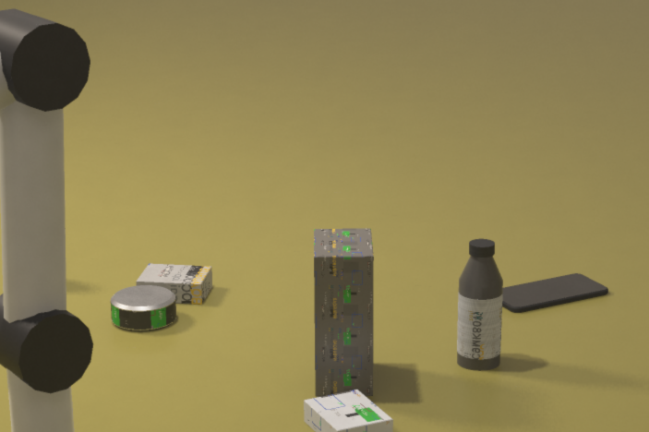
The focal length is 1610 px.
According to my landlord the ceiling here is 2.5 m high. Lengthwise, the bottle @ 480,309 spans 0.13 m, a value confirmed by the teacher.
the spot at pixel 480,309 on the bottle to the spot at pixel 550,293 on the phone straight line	0.22 m.
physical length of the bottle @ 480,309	0.13 m.
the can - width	0.07 m.
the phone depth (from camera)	1.74 m.
